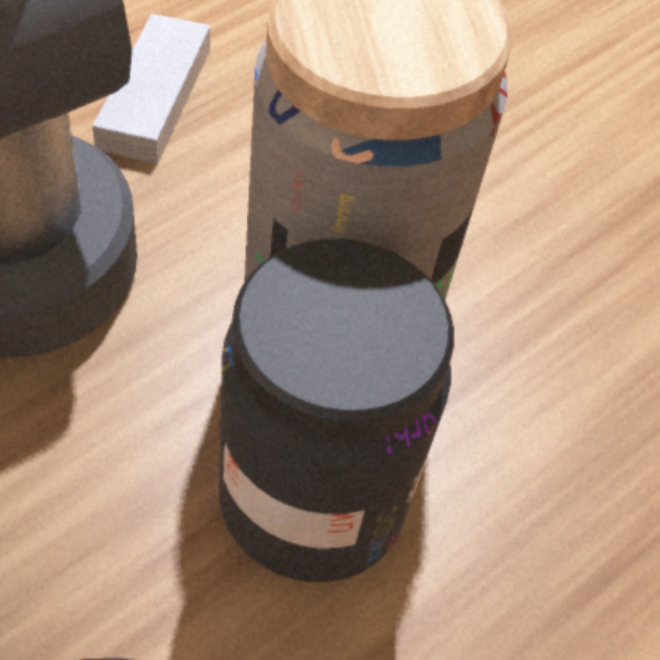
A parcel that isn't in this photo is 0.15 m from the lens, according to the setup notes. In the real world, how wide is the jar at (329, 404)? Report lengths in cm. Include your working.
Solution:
Distance from the camera ≈ 27.9 cm
Edge pixels: (220, 380), (433, 439)
Span in the image = √((433 - 220)² + (439 - 380)²) = 221 px
Focal length ≈ 1050 px
Physical span = distance from the camera · span in the image / focal length = 27.9 · 221 / 1050 = 5.9 cm
